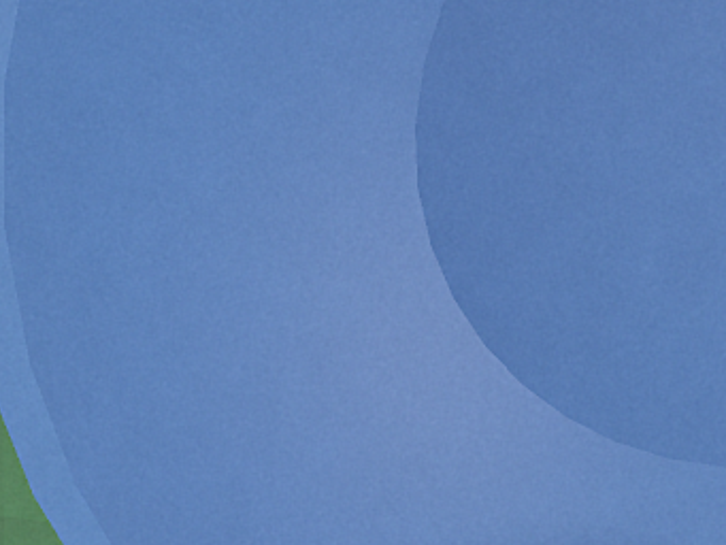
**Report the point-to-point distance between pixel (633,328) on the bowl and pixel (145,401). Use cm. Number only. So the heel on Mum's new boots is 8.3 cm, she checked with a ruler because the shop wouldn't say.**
4.1

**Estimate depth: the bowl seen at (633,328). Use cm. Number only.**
11

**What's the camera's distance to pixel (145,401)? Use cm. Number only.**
9.4

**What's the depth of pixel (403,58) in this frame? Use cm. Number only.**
10.3

